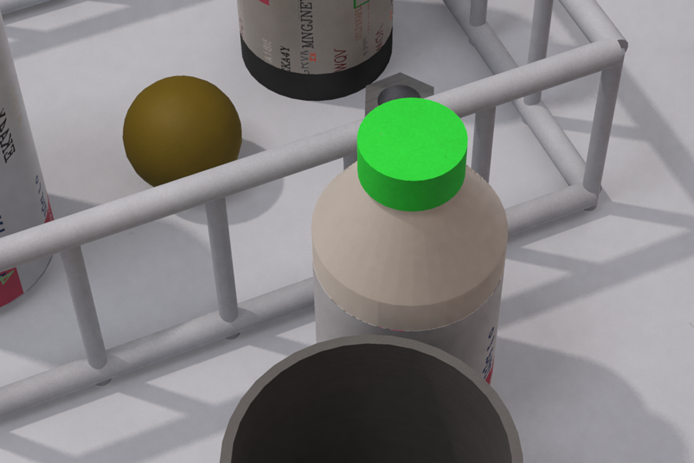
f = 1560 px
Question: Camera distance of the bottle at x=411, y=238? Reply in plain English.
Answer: The range from the camera to the bottle at x=411, y=238 is 0.427 m.

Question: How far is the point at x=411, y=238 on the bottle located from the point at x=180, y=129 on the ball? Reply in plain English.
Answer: Going straight from the point at x=411, y=238 on the bottle to the point at x=180, y=129 on the ball covers 0.141 m.

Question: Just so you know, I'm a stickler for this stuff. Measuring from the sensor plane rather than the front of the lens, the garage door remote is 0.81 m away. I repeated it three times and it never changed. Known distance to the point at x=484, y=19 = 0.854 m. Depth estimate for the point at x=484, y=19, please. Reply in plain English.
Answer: Seen from the camera, the point at x=484, y=19 lies at a depth of 0.854 m.

